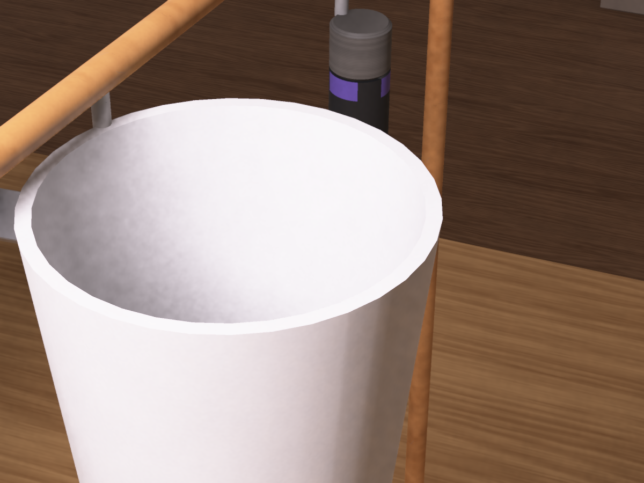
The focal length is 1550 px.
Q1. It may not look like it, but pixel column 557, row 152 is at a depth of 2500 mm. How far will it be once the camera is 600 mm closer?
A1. 1900 mm

